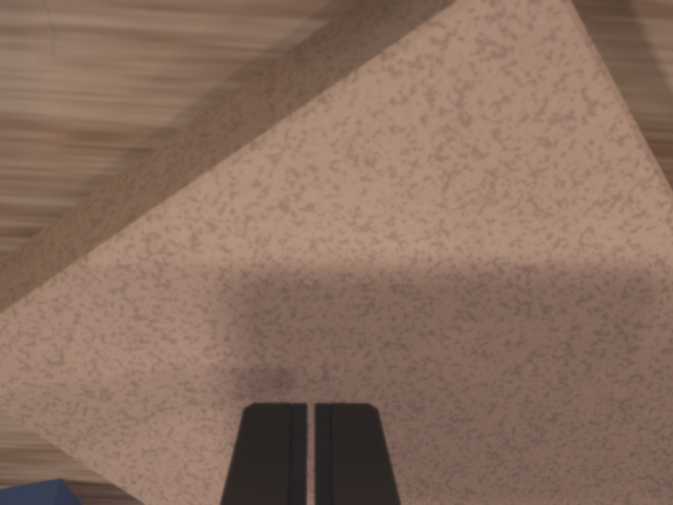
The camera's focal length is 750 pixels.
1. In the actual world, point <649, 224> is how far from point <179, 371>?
0.067 m
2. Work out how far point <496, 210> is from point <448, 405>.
0.036 m
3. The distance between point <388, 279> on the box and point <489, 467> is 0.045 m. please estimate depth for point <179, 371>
0.108 m
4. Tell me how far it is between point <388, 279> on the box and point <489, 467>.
0.045 m
